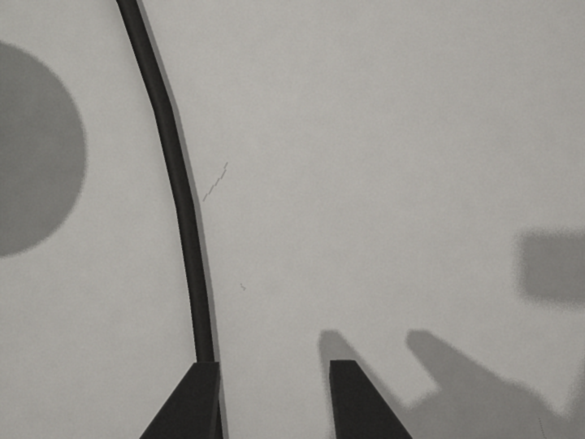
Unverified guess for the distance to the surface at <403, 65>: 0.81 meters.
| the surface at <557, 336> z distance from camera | 0.2 meters |
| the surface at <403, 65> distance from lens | 0.19 meters |
